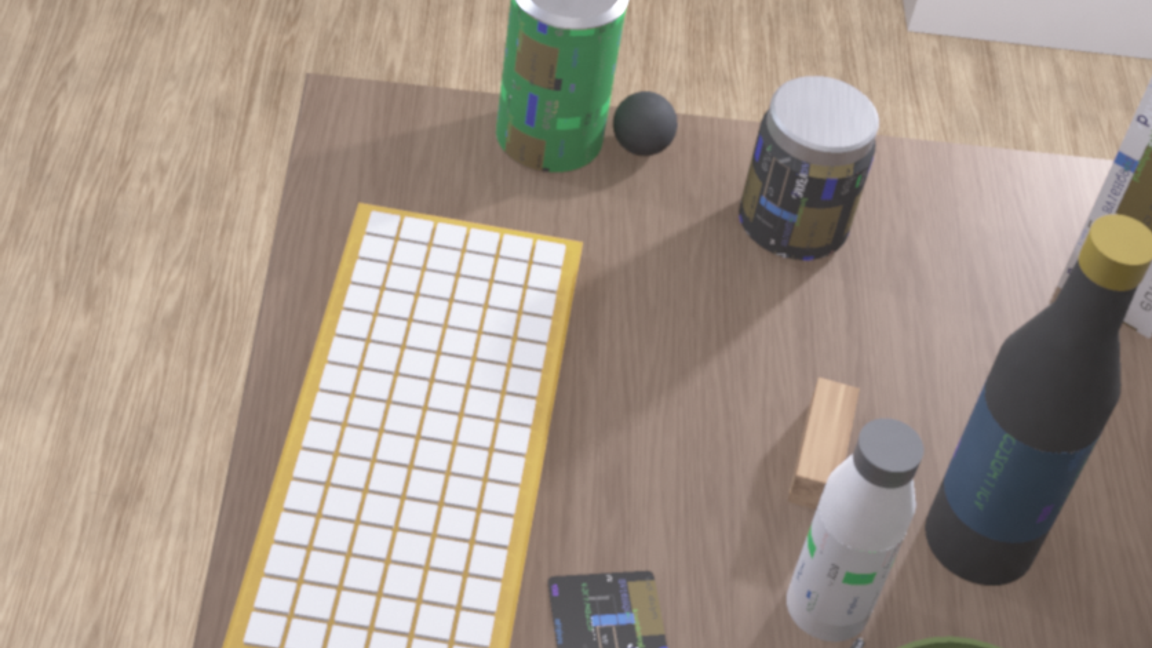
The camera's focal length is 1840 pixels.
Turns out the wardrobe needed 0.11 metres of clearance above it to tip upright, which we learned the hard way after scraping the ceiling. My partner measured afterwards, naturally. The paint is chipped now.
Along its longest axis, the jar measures 0.11 metres.
